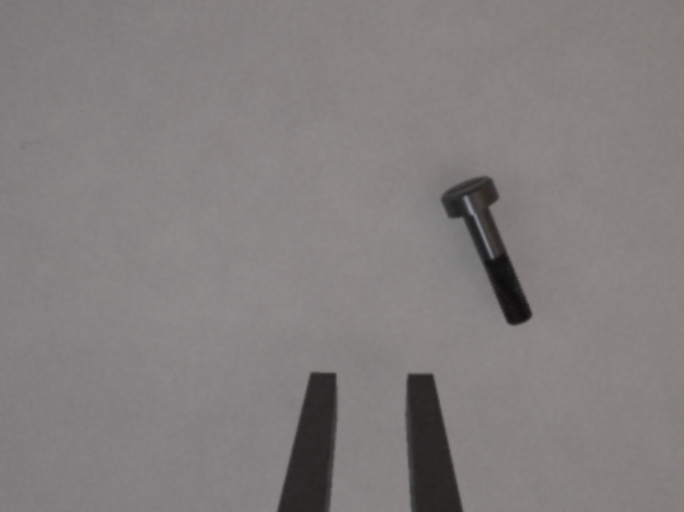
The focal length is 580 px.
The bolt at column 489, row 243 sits 11.6 cm from the camera.
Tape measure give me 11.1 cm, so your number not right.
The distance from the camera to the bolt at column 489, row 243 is 11.1 cm.
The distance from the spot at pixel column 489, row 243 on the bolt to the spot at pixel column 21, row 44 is 10 cm.
